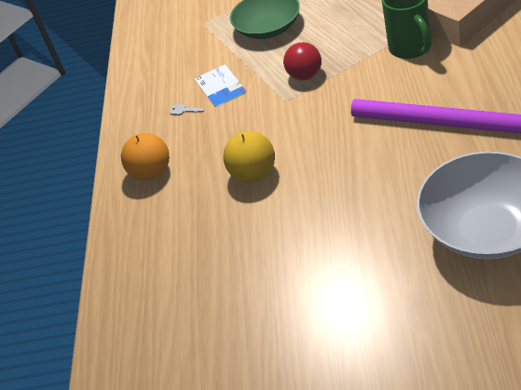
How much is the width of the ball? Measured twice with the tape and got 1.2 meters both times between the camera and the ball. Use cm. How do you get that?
Depth ≈ 120.0 cm (given)
Endpoints: (289, 74), (315, 48)
Apparent span = √((315 - 289)² + (74 - 48)²) = 37 px
Focal length ≈ 890 px
Actual span = depth × apparent span / focal length = 120.0 × 37 / 890 = 5.0 cm
